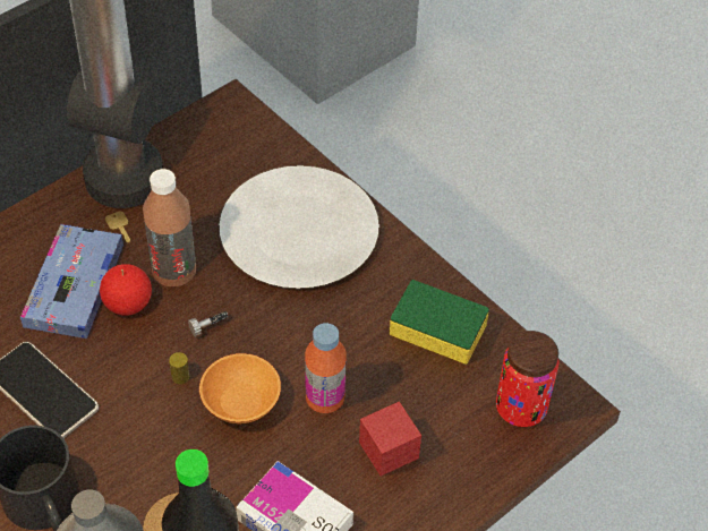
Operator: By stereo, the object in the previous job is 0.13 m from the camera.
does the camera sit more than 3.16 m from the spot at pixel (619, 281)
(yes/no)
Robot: No
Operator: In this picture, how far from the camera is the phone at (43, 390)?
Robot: The phone at (43, 390) is at a depth of 1.69 m.
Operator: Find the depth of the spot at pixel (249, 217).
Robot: The camera sees the spot at pixel (249, 217) at a depth of 1.87 m.
